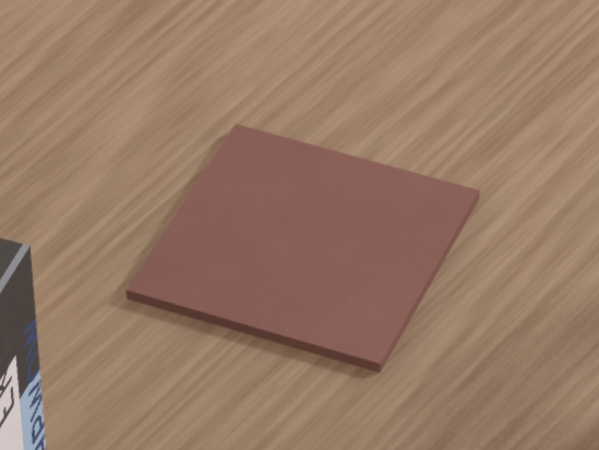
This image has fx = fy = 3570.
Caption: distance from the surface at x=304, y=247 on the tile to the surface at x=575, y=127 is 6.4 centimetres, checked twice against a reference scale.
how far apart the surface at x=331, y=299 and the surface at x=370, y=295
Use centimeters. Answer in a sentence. It comes to 0.7 centimetres.
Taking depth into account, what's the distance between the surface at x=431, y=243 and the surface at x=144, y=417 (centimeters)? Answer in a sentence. It comes to 6.8 centimetres.
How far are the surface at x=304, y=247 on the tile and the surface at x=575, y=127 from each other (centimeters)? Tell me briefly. Straight line: 6.4 centimetres.
